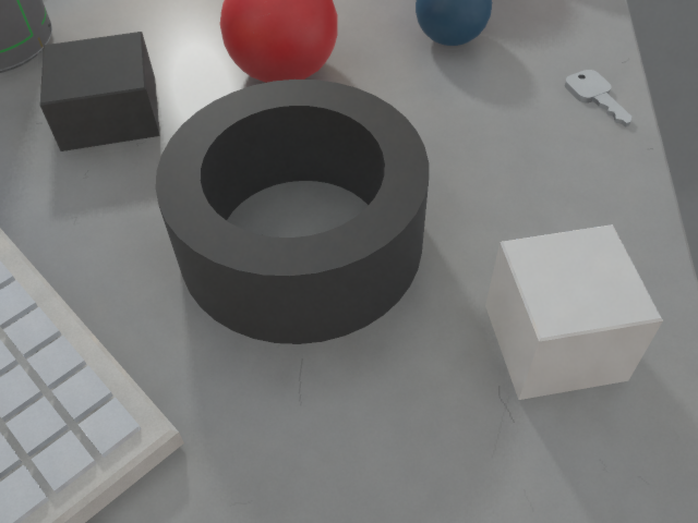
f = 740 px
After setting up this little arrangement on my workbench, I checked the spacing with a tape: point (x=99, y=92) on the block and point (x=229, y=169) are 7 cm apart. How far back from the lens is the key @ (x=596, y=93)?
33.7 cm

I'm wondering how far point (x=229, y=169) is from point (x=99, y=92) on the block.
7 cm

